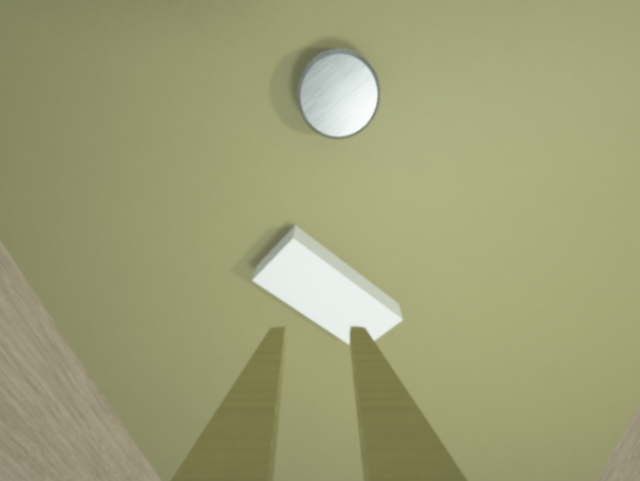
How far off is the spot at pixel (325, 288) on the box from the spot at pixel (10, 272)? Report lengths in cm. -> 158.9 cm
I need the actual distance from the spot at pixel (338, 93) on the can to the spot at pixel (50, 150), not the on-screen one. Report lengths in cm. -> 35.8 cm
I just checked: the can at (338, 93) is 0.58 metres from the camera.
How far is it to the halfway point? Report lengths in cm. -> 29 cm
